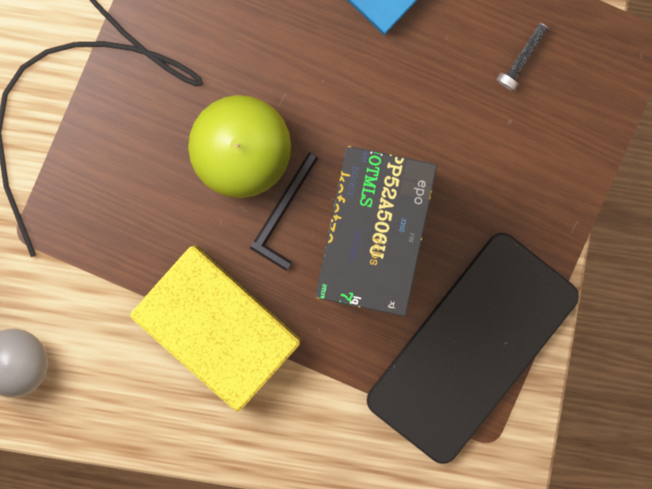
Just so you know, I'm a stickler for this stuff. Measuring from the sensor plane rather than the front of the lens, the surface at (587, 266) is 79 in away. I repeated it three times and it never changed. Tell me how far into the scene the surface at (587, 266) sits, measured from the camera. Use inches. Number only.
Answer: 79
